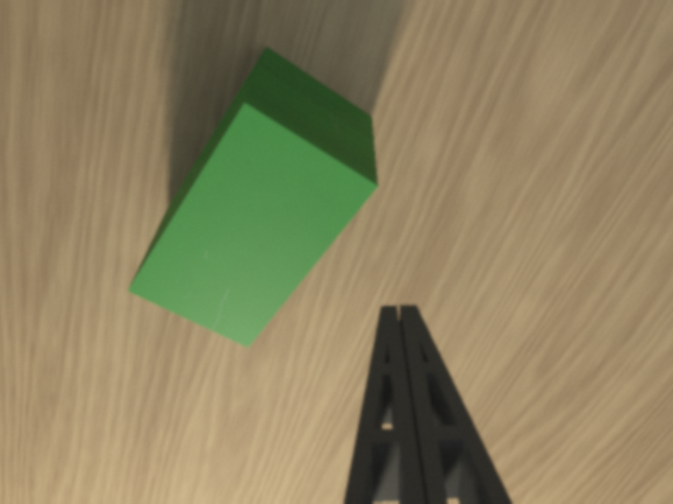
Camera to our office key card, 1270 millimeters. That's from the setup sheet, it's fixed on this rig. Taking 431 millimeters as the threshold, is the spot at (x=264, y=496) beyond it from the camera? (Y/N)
N

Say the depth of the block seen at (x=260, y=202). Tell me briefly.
The distance between the lens and the block seen at (x=260, y=202) is 163 millimeters.

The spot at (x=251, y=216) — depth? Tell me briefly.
The spot at (x=251, y=216) sits 165 millimeters from the camera.

